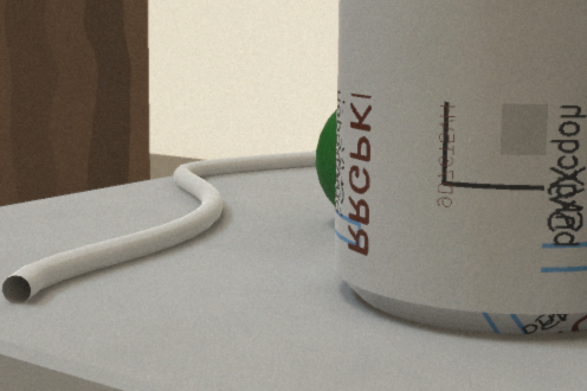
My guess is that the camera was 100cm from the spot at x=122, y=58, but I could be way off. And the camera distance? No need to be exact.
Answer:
I'd estimate 86cm.
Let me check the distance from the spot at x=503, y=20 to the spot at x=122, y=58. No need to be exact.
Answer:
Close to 69cm.
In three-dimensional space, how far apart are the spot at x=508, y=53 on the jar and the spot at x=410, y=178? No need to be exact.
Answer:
Straight line: 3cm.
